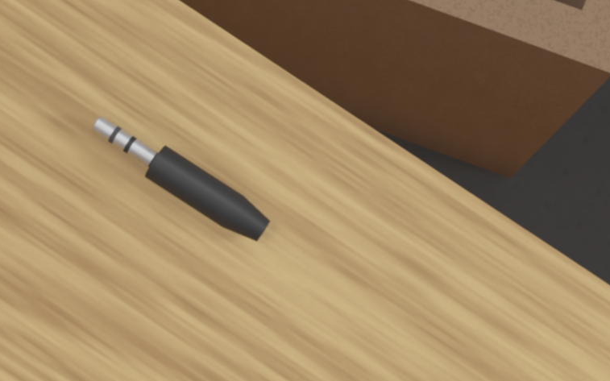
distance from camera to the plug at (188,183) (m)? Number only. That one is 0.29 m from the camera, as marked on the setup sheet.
0.29
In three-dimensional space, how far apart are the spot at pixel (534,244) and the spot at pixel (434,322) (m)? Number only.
0.019
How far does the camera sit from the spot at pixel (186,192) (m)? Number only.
0.29
